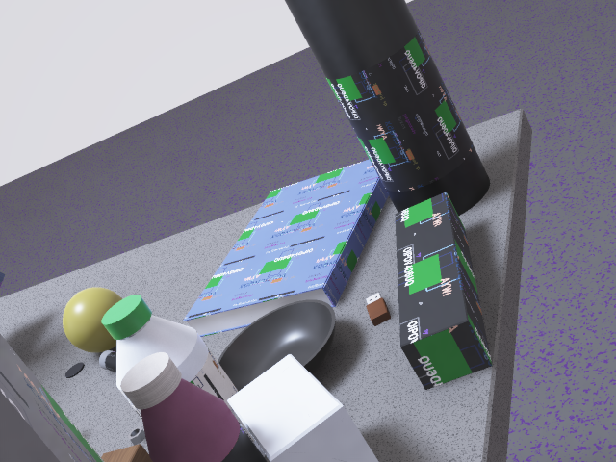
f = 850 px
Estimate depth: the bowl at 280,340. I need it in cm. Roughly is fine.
70 centimeters

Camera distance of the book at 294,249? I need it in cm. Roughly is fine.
80 centimeters

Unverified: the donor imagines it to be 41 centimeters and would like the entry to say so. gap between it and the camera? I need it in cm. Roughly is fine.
80 centimeters

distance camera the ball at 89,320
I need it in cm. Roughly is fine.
83 centimeters

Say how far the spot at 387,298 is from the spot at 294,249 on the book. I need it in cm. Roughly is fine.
14 centimeters

